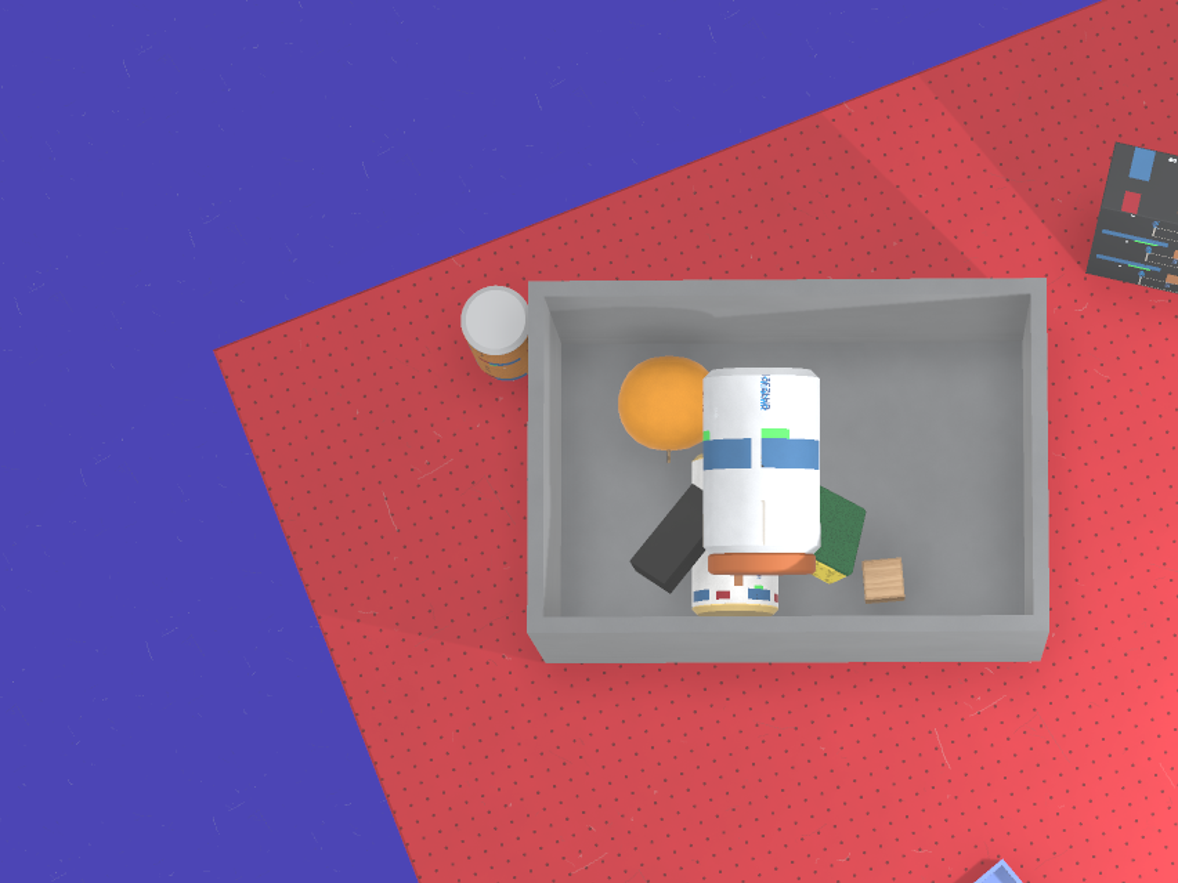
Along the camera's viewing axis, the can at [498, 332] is 3.9m out.
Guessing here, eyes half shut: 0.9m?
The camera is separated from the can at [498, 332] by 3.9m.
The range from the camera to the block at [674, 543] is 4m.
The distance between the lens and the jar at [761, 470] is 3.9m.
